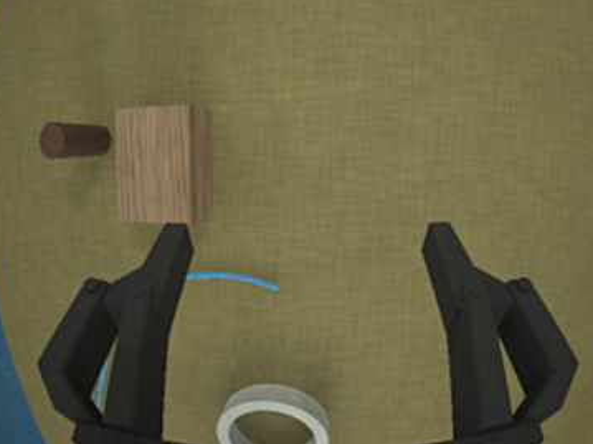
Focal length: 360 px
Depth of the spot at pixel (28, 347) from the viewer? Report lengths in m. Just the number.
0.317
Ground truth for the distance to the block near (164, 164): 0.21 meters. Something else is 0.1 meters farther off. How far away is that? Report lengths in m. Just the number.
0.31
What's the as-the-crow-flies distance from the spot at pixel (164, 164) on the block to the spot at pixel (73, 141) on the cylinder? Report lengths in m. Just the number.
0.072
